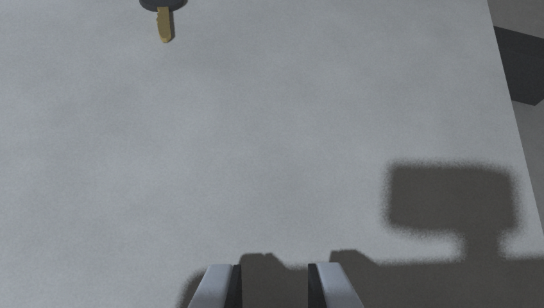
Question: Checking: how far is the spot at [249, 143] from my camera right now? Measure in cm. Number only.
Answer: 14.7

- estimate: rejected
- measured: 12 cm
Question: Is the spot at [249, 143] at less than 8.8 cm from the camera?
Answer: No.

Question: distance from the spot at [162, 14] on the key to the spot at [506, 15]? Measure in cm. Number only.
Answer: 171.1

